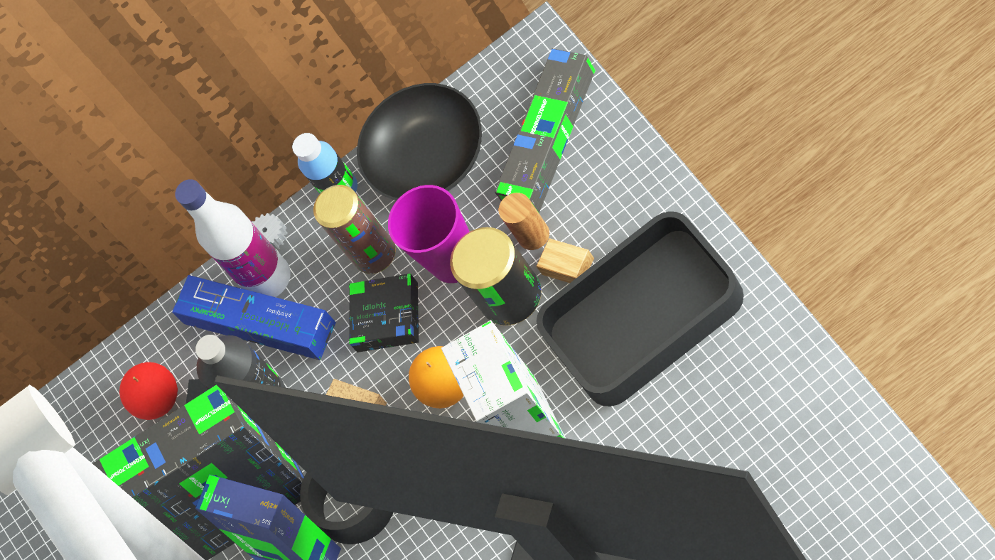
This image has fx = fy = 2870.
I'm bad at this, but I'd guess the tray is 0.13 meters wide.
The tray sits 3.18 meters from the camera.
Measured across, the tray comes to 0.14 meters.
